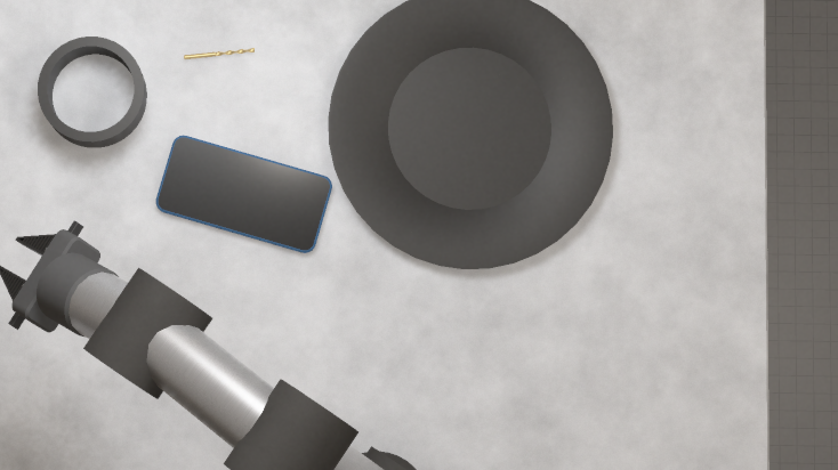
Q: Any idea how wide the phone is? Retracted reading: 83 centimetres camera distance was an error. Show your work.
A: Distance: about 219.0 cm
Edges: (233, 231), (255, 156)
Apparent span = sqrt((255 - 233)^2 + (231 - 156)^2) = 78 px
Focal length: about 2470 px
Actual span = distance * apparent span / focal length = 219.0 * 78 / 2470 = 6.9 cm
